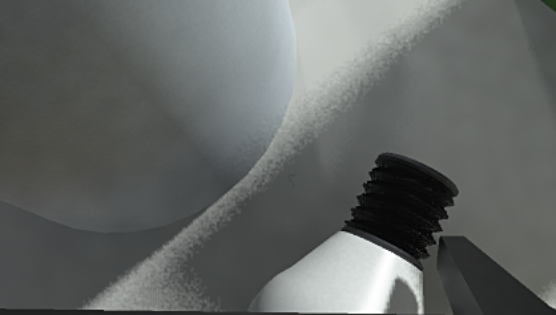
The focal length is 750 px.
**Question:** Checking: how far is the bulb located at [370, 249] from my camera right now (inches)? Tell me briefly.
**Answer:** It's 5.2 inches away.

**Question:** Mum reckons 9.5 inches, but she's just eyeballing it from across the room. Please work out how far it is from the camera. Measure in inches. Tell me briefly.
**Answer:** About 5.2 inches from the camera.

